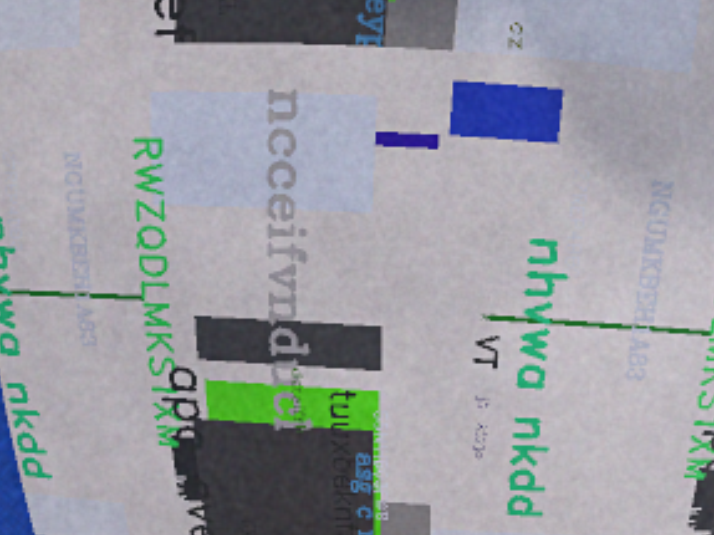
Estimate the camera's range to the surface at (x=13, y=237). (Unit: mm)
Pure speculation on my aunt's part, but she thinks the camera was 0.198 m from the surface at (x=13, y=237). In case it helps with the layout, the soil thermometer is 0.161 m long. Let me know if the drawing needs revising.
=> about 239mm
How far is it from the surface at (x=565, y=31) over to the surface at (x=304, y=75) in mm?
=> about 63mm
